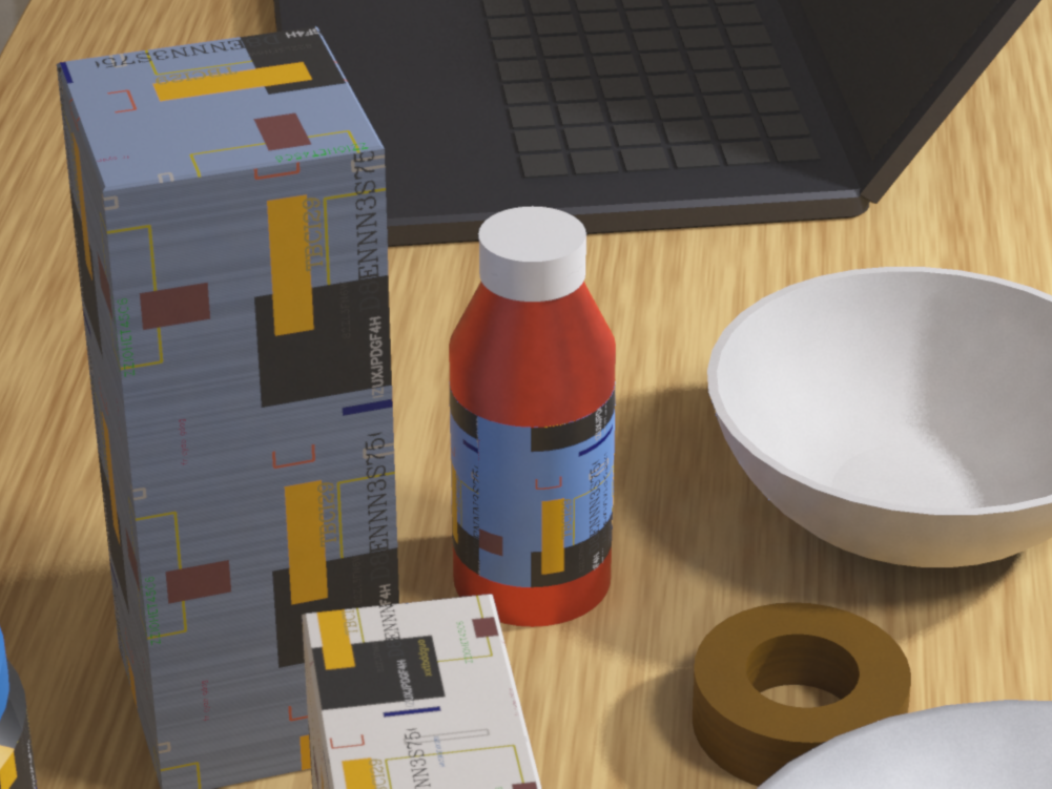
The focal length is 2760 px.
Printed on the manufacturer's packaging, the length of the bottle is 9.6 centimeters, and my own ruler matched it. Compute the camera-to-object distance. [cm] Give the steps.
Actual span = 9.6 cm, as given
Edge pixels: (532, 207), (532, 626)
Span in pixels = 626 - 207 = 419 px
Distance from the camera = focal length × actual span / span in pixels = 2760 × 9.6 / 419 = 63.2 cm
